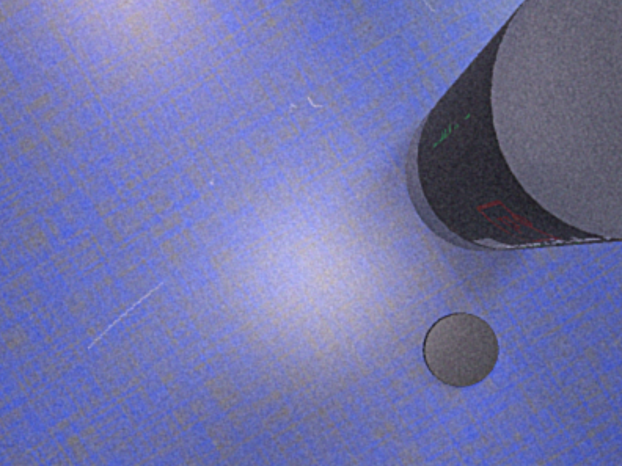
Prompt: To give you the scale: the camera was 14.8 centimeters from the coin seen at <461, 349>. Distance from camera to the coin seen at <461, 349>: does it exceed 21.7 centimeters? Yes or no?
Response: no

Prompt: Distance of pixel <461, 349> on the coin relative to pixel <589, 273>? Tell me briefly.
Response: 4.7 centimeters

